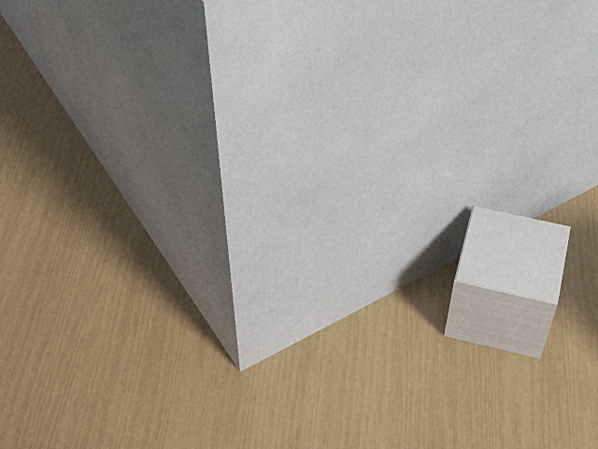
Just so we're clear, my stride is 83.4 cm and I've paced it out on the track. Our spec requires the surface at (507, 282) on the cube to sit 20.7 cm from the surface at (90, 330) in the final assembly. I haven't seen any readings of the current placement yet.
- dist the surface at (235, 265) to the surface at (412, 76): 10.6 cm
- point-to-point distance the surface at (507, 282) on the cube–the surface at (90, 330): 20.3 cm
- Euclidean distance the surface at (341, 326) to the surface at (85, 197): 16.1 cm
